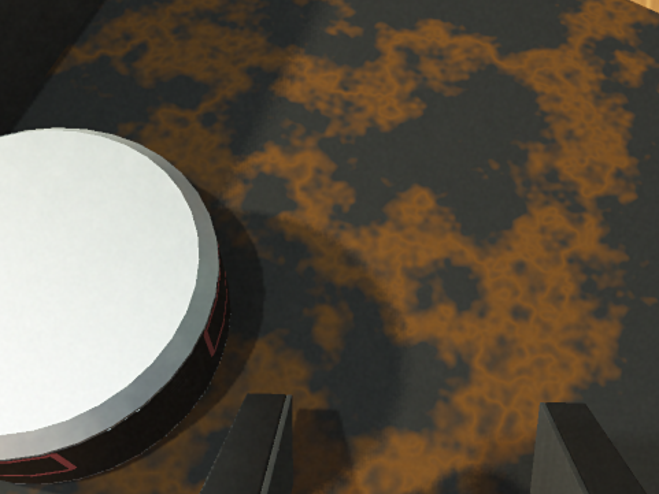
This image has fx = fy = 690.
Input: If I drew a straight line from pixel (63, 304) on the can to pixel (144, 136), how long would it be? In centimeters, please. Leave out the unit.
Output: 8.2
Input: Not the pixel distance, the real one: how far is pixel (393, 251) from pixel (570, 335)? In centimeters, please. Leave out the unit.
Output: 5.6
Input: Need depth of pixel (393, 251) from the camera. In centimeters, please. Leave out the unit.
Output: 20.3
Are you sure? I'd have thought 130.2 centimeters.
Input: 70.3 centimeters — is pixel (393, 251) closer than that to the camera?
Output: yep
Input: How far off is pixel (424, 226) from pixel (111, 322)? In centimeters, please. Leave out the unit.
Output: 9.6
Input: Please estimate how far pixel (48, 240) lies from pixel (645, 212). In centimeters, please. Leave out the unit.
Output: 17.1
